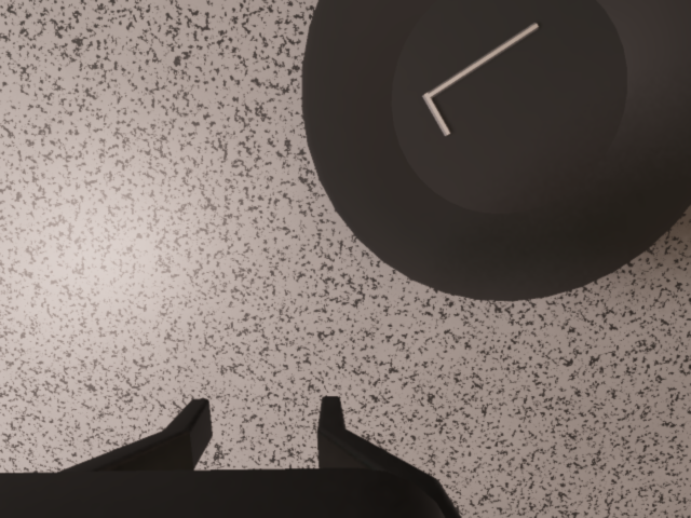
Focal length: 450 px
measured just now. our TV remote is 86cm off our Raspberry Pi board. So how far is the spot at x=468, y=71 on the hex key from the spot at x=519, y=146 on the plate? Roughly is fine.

~4cm

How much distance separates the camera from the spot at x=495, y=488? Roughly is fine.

~27cm

